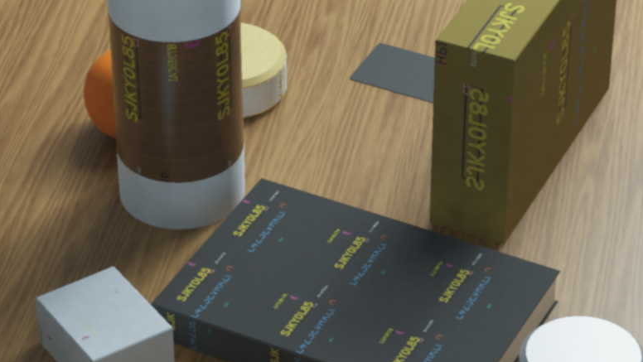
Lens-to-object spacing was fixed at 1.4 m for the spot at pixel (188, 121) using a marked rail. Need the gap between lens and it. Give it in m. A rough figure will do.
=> 1.4 m
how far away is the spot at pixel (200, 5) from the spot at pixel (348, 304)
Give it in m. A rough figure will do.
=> 0.2 m
